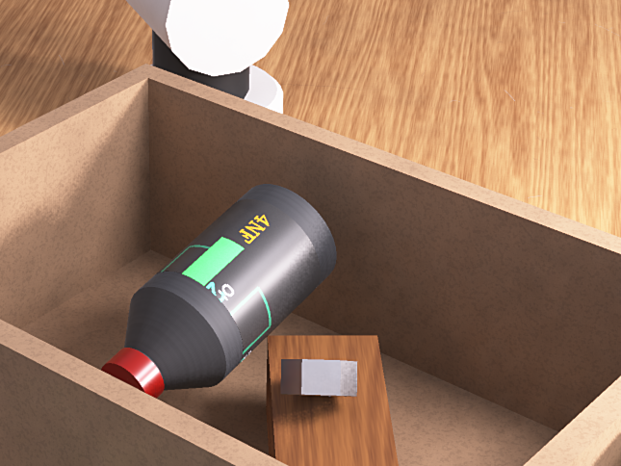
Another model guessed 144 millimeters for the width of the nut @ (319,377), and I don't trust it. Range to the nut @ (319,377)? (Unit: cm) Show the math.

Real size: about 1.6 cm
Edges: (318, 395), (319, 361)
Apparent size = sqrt((319 - 318)^2 + (395 - 361)^2) = 34 px
Focal length: about 1800 px
Distance from the camera = focal length * real size / apparent size = 1800 * 1.6 / 34 = 84.7 cm
